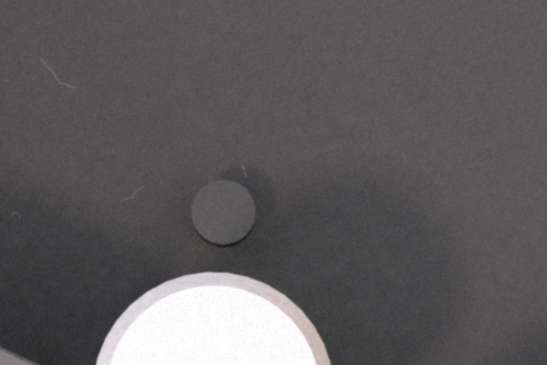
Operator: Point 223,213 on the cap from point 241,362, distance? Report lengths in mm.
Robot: 114
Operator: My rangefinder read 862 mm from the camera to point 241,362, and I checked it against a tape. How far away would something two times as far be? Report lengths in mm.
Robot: 1724
